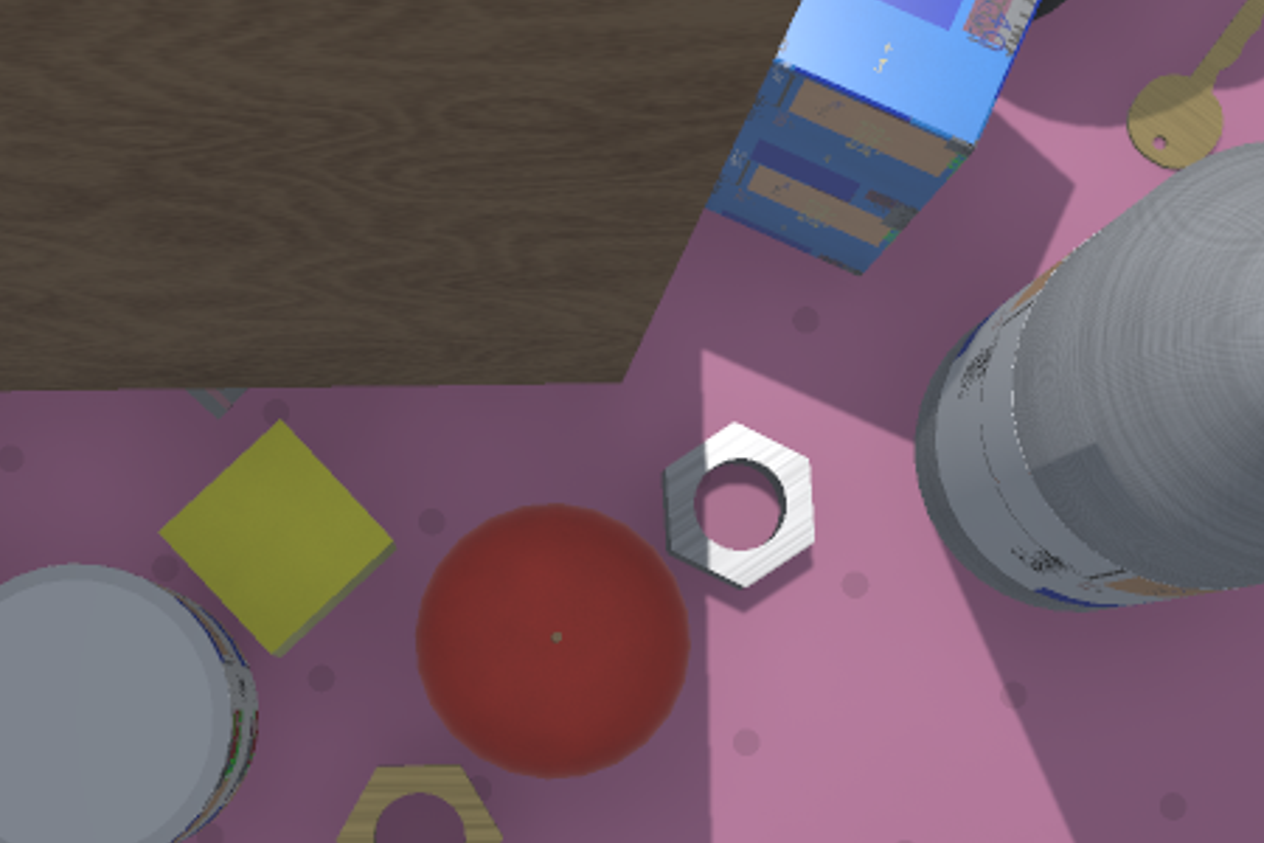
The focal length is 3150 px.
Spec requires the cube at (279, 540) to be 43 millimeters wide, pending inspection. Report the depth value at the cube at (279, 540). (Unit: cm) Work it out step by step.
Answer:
Real size ≈ 4.2 cm
Opposite edges: (219, 594), (338, 483)
Apparent size = √((338 − 219)² + (594 − 483)²) = 163 px
Depth = focal length × real size / apparent size = 3150 × 4.2 / 163 = 81.2 cm
